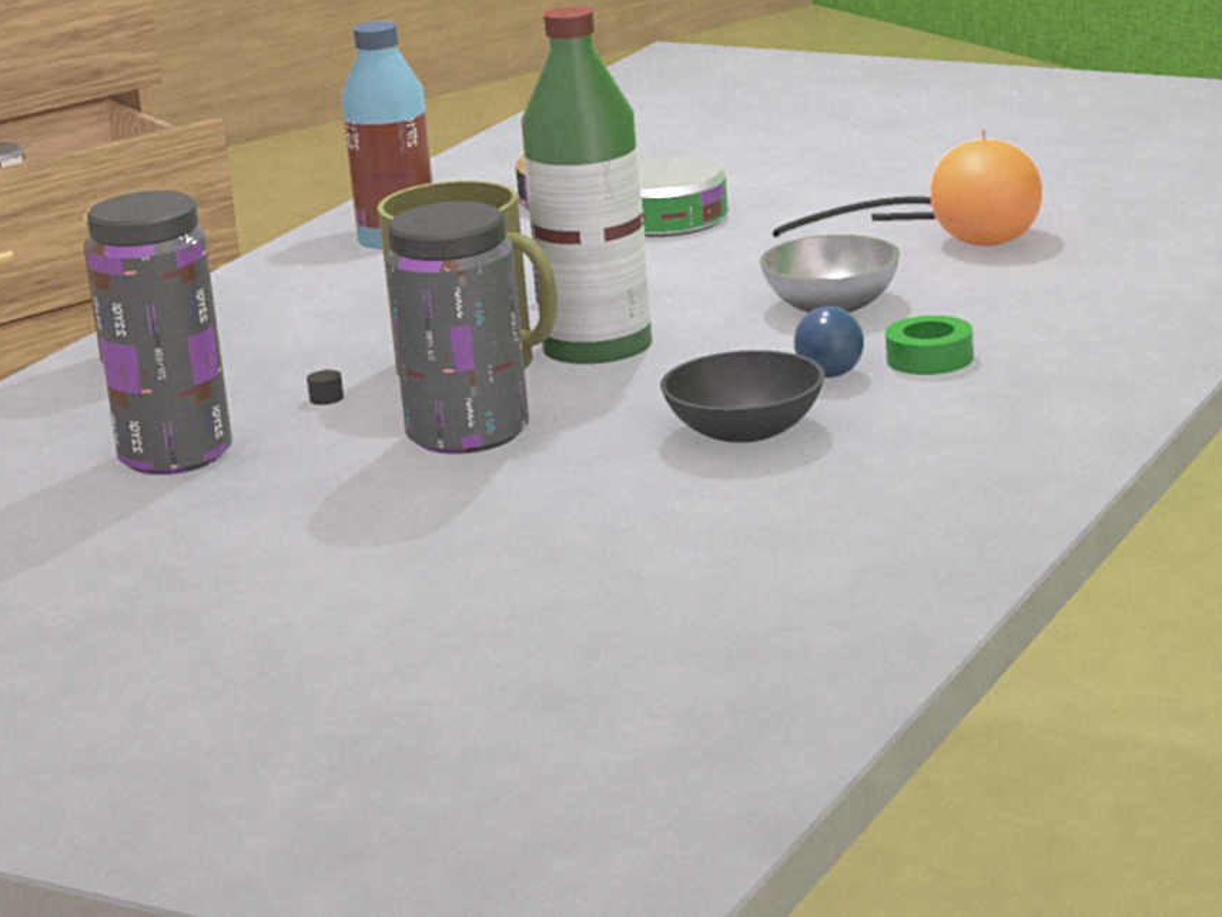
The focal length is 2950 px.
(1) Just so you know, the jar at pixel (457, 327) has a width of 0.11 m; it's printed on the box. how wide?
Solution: 0.11 m
